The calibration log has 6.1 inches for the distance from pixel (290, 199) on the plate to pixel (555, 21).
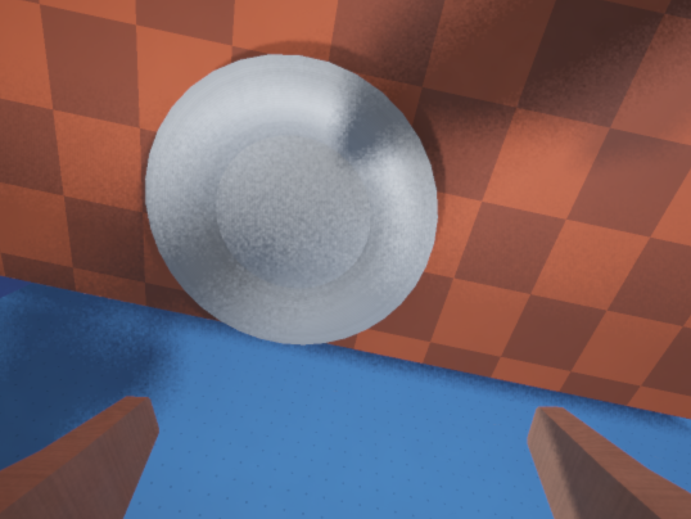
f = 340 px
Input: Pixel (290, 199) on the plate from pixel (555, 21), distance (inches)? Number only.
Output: 6.1
